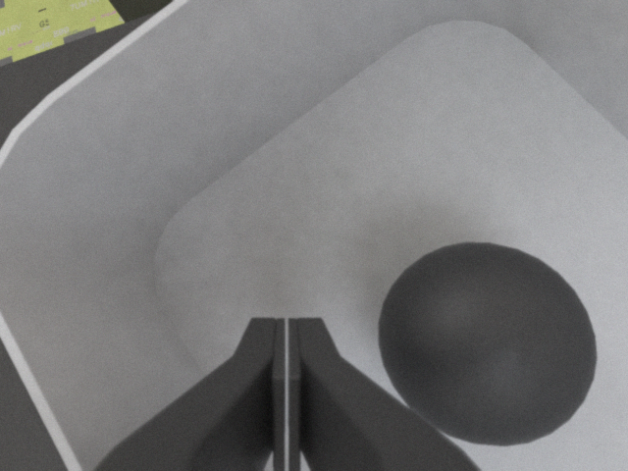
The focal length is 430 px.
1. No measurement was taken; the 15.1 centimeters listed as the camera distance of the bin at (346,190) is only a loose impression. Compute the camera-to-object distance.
16.1 centimeters
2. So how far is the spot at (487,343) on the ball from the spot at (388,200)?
7.3 centimeters
